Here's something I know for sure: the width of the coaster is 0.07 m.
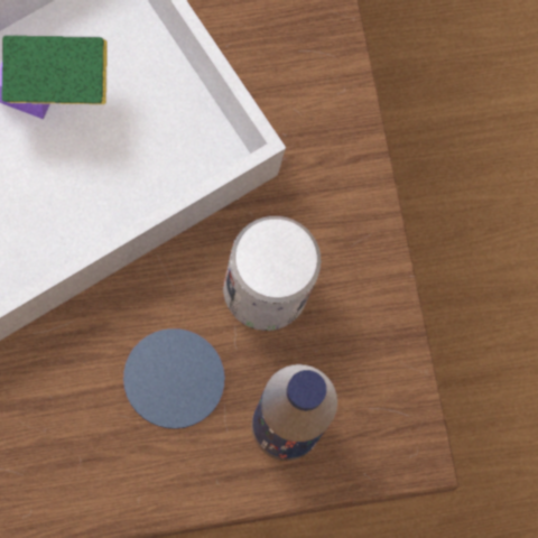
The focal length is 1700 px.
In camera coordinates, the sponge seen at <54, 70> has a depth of 1.17 m.
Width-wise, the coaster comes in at 0.07 m.
